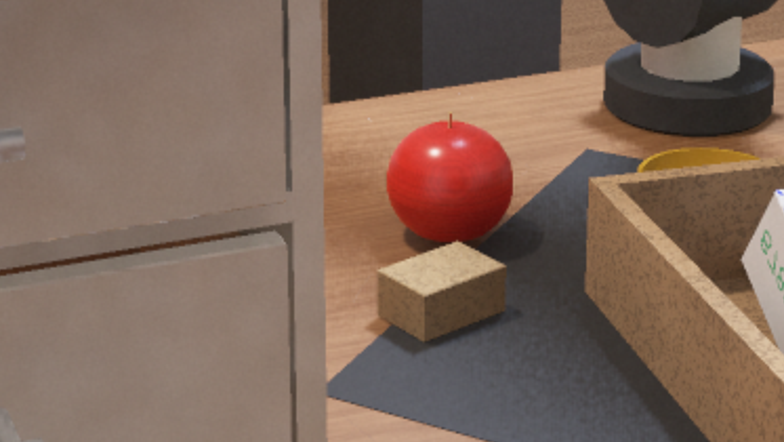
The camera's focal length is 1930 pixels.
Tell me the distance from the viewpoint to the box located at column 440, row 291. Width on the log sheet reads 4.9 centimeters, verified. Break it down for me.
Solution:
Real size ~ 4.9 cm, as given
Opposite edges: (428, 254), (455, 329)
Apparent size = sqrt((455 - 428)**2 + (329 - 254)**2) = 80 px
Depth = focal length * real size / apparent size = 1930 * 4.9 / 80 = 118.2 cm
